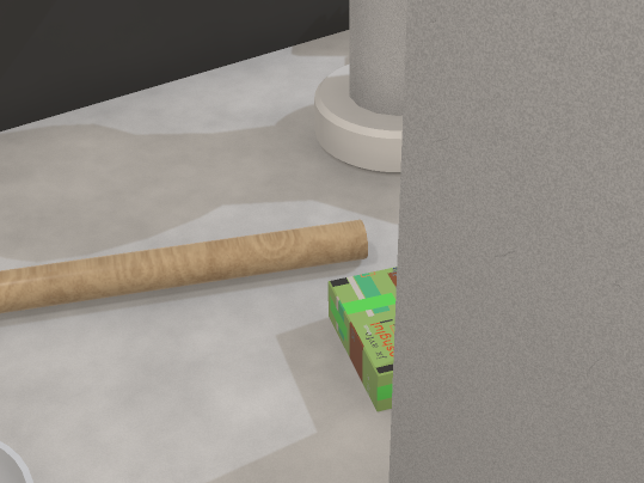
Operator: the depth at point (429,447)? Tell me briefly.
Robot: The range from the camera to point (429,447) is 43.1 cm.
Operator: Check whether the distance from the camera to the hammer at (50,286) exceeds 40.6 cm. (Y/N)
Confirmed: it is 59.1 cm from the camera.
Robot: Y
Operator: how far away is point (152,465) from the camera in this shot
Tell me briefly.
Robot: The distance between the lens and point (152,465) is 50.6 cm.
